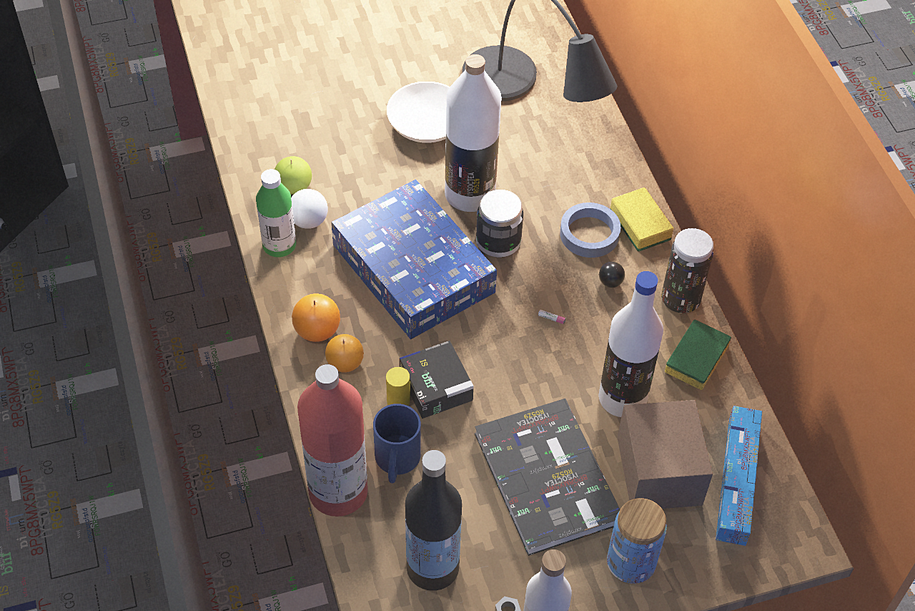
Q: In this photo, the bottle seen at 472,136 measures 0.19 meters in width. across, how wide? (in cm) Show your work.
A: Real size ≈ 19.0 cm, as given
Answer: 19.0 cm
